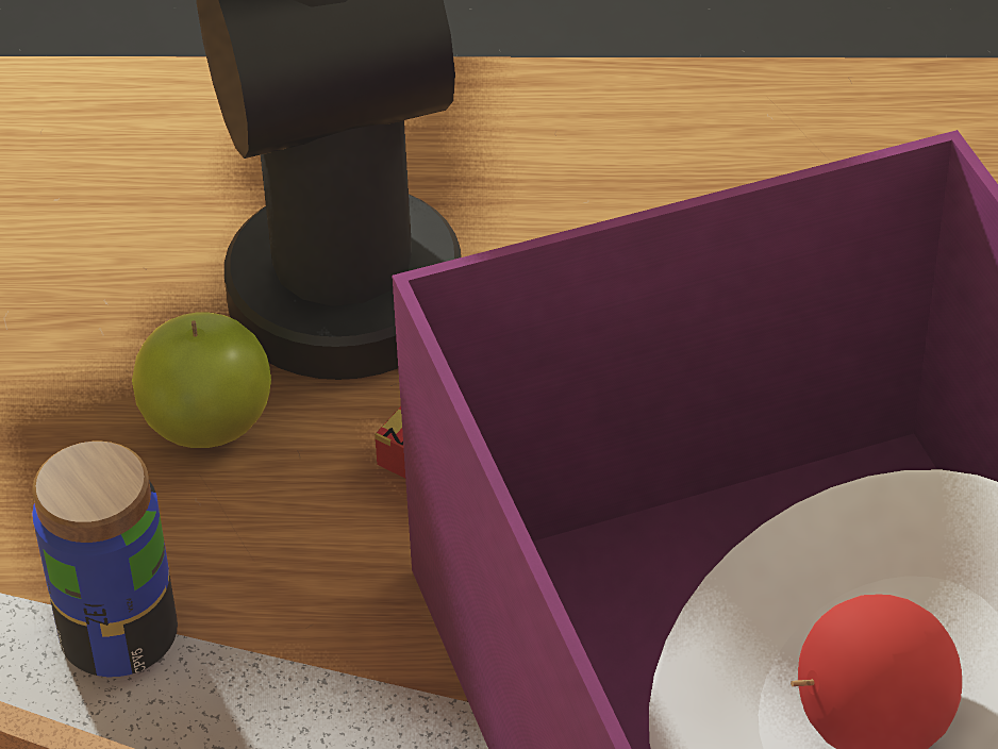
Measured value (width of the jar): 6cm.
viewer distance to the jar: 129cm
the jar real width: 6cm
